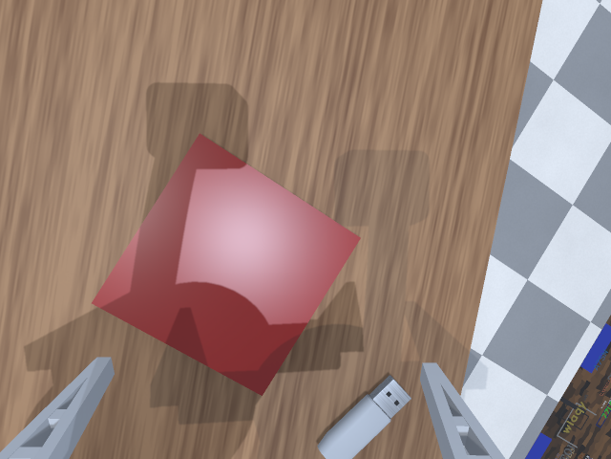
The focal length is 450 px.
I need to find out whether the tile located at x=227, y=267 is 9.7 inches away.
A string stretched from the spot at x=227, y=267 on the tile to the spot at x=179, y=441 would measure 2.8 inches.
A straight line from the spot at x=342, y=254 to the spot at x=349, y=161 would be 1.5 inches long.
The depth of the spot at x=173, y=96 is 6.6 inches.
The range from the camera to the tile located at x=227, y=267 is 6.8 inches.
